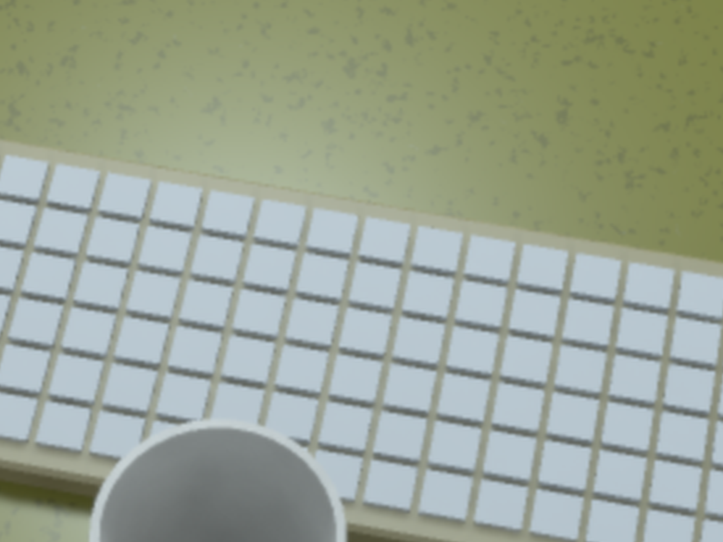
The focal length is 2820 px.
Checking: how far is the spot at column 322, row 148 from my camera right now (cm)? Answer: 104.7
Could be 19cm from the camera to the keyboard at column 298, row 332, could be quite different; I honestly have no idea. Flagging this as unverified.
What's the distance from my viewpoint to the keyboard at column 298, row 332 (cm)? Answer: 98.8
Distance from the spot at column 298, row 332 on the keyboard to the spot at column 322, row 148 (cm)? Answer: 9
